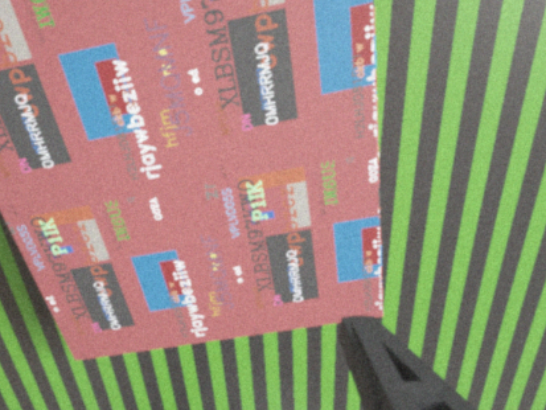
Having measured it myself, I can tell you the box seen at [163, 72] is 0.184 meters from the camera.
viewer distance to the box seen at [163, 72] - 0.184 meters
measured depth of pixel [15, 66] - 0.173 meters
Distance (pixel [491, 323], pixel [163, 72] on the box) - 0.305 meters
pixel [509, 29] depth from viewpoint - 0.237 meters
